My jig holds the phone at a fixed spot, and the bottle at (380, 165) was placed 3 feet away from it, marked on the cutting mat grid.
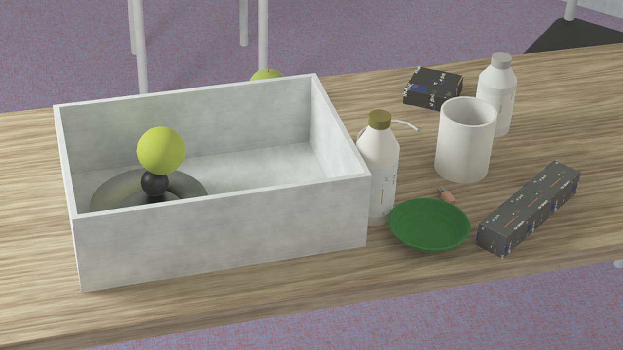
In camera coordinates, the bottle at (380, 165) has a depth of 3 feet.
